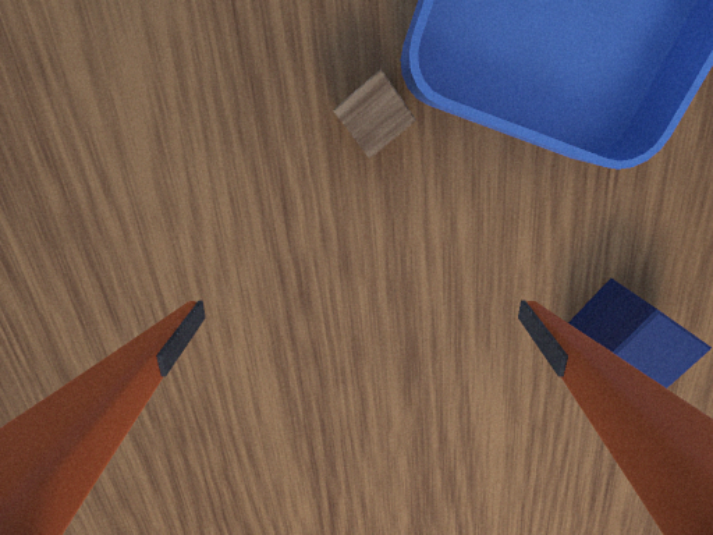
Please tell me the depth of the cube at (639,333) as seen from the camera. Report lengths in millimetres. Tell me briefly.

It's roughly 170 mm from the lens.

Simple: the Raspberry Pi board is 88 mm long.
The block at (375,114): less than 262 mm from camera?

yes

